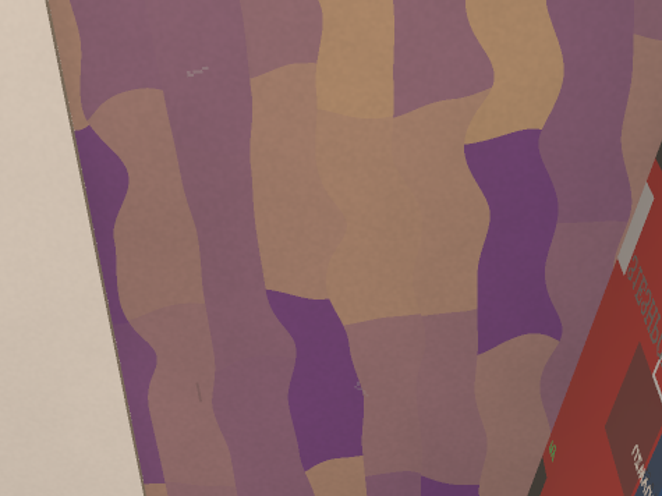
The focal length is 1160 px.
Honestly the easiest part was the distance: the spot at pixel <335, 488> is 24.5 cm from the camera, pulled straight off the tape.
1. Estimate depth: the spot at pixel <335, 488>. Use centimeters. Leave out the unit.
24.5
